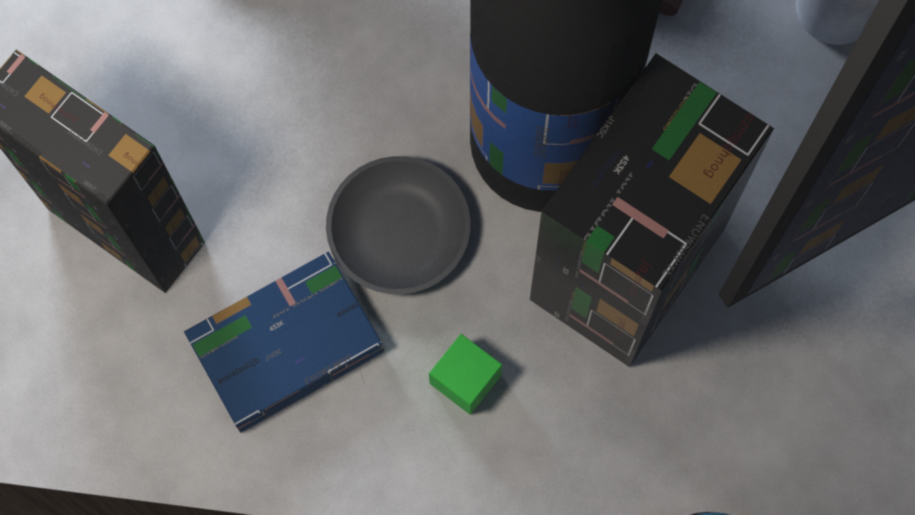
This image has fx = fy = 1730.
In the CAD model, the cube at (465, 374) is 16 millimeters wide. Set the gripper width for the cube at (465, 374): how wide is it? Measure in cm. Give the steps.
Actual span ~ 1.6 cm (given)
There's nothing to calculate: the width is 1.6 cm.
